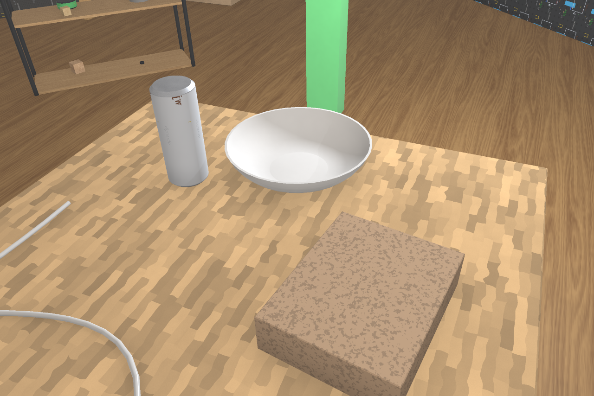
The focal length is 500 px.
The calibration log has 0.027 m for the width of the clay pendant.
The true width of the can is 0.051 m.
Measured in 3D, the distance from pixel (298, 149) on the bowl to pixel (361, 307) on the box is 0.329 m.
